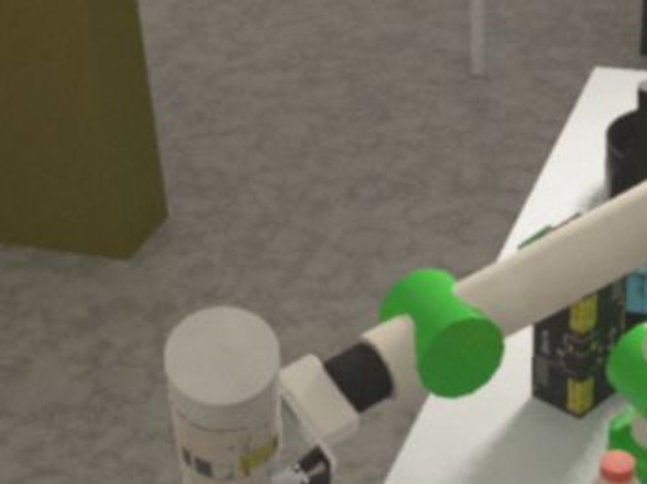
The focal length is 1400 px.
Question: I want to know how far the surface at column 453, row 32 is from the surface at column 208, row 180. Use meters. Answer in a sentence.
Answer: The distance is about 1.12 m.

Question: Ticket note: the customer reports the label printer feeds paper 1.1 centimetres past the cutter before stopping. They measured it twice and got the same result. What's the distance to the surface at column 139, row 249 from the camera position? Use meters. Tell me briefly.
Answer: 3.26 m.

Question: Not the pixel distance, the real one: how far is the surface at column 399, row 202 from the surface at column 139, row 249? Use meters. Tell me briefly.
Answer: 0.63 m or so.

